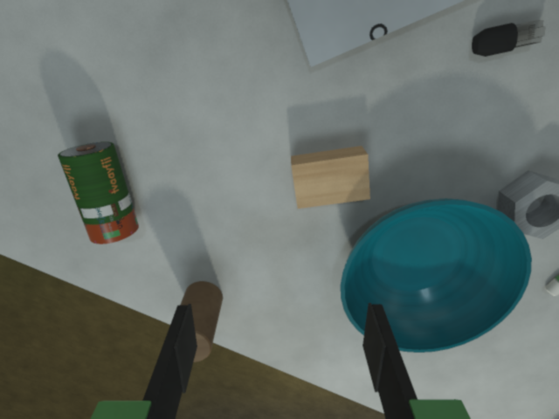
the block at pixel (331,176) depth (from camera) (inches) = 9.1
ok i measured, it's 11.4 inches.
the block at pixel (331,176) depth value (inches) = 11.4
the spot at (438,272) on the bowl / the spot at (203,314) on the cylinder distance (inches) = 9
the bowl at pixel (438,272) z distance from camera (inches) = 13.9
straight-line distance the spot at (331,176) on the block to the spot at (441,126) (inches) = 4
